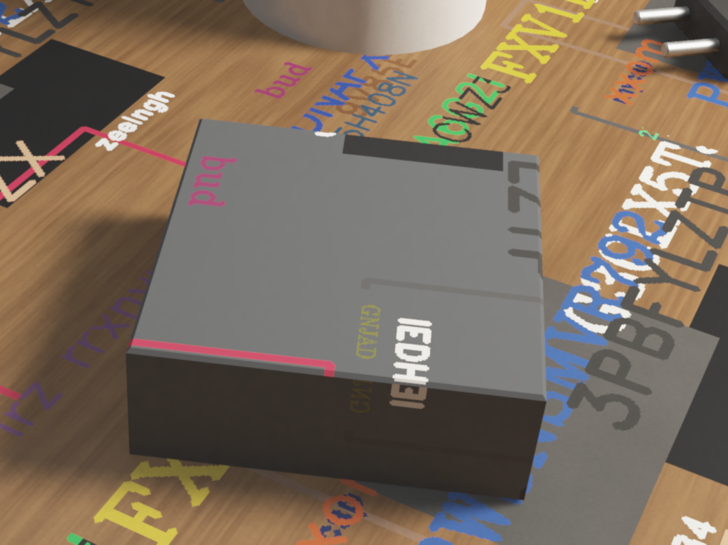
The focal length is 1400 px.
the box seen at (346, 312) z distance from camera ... 27.1 centimeters
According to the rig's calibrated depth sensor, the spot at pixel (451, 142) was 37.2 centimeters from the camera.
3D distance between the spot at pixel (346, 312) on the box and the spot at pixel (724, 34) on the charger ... 18.6 centimeters
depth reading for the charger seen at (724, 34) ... 40.4 centimeters
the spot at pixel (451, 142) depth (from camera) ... 37.2 centimeters
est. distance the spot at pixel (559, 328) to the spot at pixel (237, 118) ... 11 centimeters
